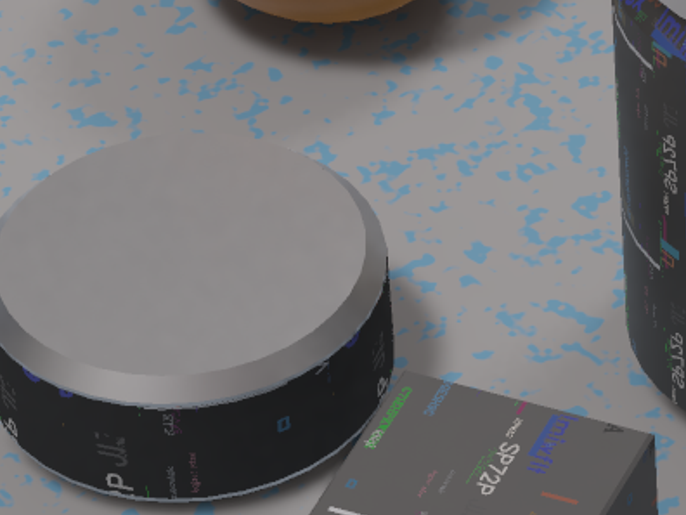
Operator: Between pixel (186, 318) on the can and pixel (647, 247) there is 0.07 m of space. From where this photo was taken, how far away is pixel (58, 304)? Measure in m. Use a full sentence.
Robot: Pixel (58, 304) has a depth from the camera of 0.96 m.
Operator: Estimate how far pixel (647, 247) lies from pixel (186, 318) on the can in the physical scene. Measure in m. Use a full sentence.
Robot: A straight line from pixel (186, 318) on the can to pixel (647, 247) would be 0.07 m long.
